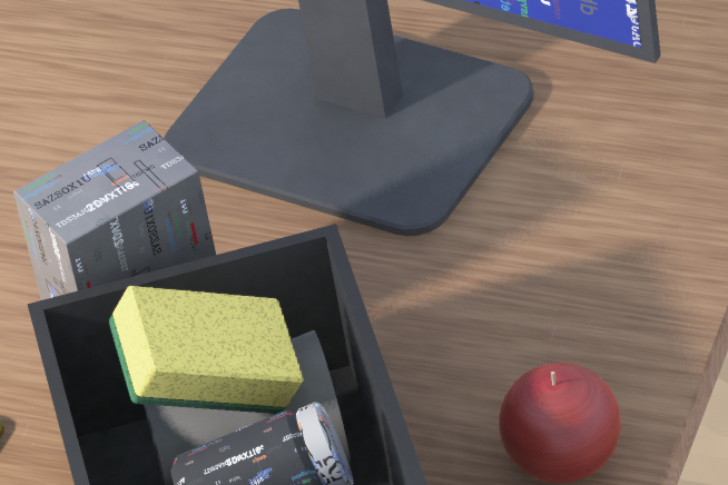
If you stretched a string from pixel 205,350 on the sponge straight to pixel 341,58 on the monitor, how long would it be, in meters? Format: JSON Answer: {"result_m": 0.37}
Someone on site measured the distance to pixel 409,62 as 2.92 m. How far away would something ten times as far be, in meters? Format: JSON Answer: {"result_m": 29.2}
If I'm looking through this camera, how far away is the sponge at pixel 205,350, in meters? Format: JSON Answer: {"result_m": 2.55}
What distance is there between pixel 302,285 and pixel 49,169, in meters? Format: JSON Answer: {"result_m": 0.3}
